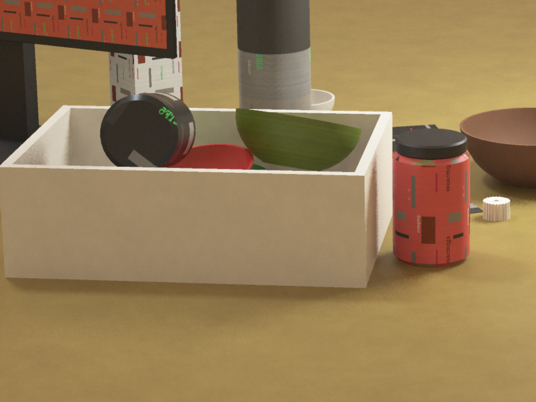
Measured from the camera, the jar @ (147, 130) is 2.19 m away.
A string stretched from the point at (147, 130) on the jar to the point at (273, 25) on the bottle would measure 0.35 m.
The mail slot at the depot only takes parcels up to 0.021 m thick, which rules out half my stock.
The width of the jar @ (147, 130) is 0.08 m.
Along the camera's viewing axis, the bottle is 2.49 m out.
